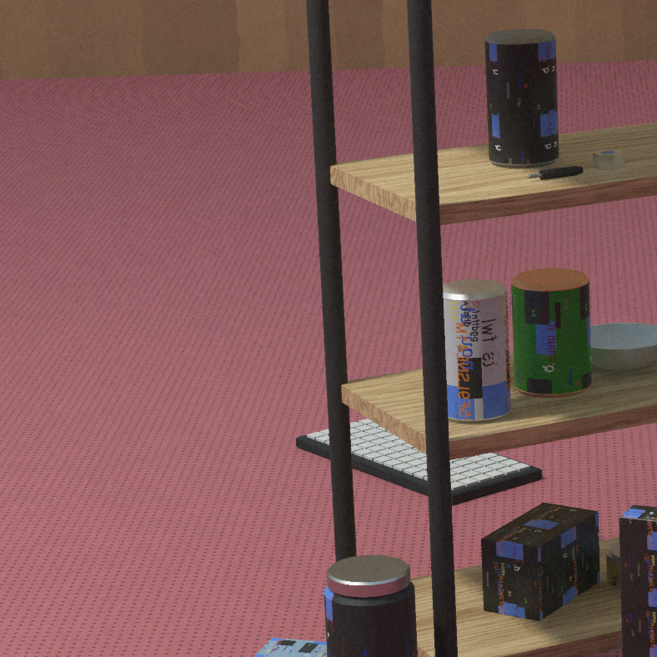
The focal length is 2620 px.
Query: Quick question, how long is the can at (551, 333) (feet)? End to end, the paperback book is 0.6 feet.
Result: 0.4
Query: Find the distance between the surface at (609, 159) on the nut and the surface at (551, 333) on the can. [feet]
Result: 0.6
